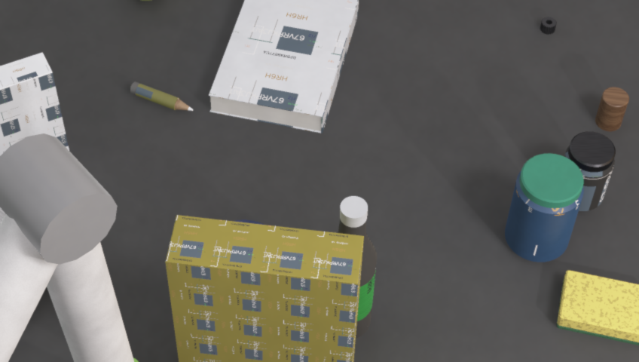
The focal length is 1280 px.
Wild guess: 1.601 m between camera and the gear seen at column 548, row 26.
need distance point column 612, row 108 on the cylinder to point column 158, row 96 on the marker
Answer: 0.618 m
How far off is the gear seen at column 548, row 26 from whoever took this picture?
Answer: I'd estimate 1.864 m.
